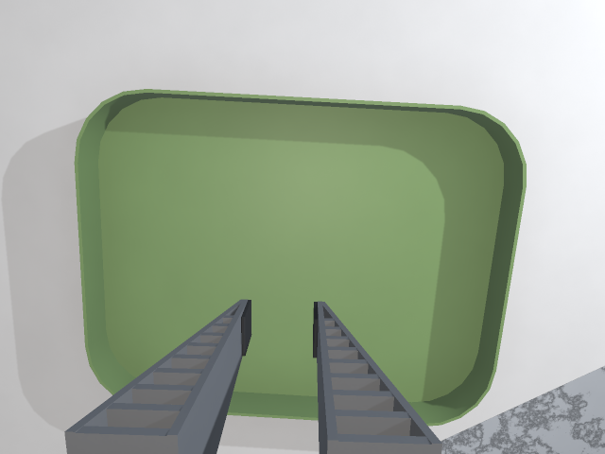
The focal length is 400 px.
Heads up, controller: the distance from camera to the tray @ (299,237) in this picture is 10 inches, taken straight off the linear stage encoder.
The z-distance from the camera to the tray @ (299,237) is 10 inches.
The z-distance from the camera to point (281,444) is 11.3 inches.
